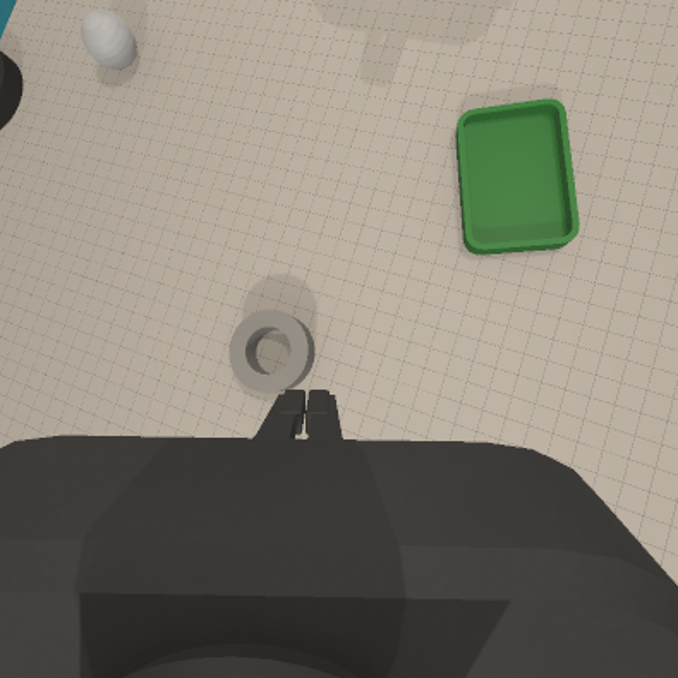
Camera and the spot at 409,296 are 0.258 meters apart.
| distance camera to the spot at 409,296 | 0.258 meters |
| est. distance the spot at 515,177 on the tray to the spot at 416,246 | 0.08 meters |
